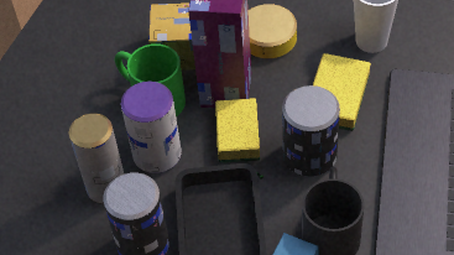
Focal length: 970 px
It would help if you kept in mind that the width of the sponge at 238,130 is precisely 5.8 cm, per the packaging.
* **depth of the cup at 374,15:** 142.9 cm
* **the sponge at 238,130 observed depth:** 137.8 cm
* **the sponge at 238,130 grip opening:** 5.8 cm
